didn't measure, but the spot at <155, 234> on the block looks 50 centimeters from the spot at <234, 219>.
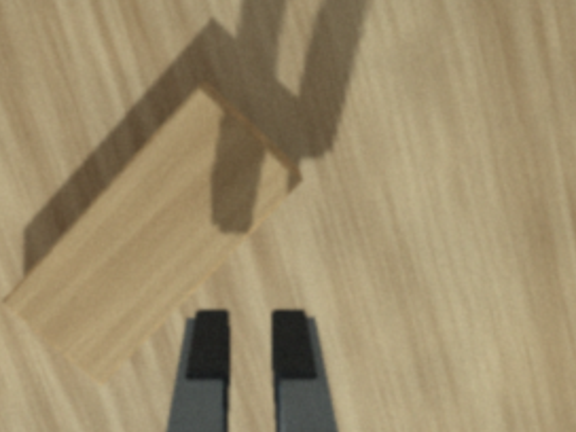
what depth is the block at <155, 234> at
15 centimeters
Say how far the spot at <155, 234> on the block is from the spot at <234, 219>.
2 centimeters
